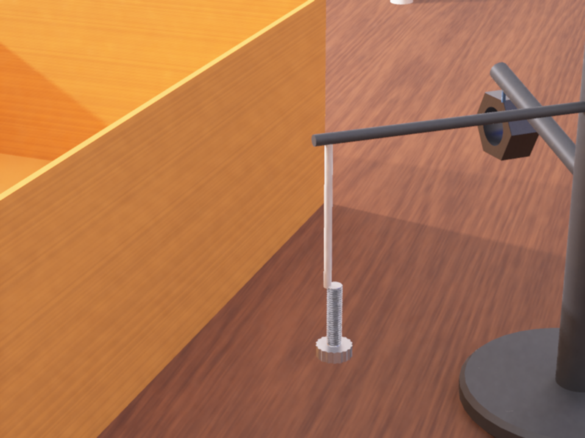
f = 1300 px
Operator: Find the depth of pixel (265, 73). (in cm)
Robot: 88.5cm
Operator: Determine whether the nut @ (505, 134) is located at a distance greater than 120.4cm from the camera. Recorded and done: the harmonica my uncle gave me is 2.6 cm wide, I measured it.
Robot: No
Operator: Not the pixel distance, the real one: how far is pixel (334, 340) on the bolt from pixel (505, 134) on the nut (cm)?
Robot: 19.6cm
